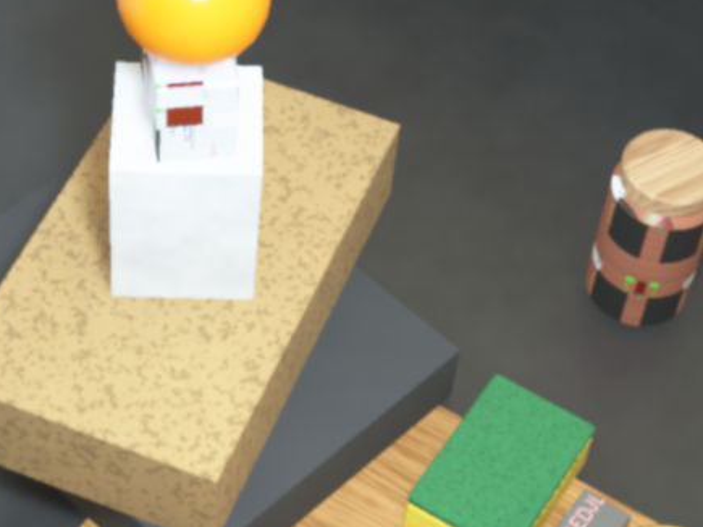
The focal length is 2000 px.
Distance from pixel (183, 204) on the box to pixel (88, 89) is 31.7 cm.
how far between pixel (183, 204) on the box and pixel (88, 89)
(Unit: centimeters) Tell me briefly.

Straight-line distance, pixel (183, 204) on the box to pixel (88, 89): 31.7 cm.

